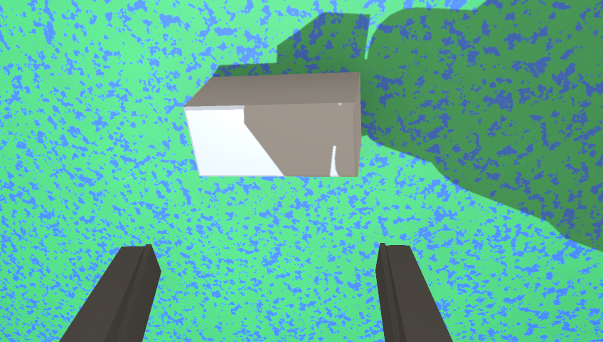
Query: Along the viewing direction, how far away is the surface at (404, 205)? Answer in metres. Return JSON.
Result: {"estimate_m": 0.262}
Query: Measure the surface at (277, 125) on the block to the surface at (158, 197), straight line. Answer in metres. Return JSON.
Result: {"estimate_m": 0.122}
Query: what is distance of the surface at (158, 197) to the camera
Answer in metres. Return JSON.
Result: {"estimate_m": 0.287}
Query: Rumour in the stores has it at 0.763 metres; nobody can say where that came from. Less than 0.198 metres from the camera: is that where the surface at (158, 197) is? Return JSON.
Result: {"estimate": false}
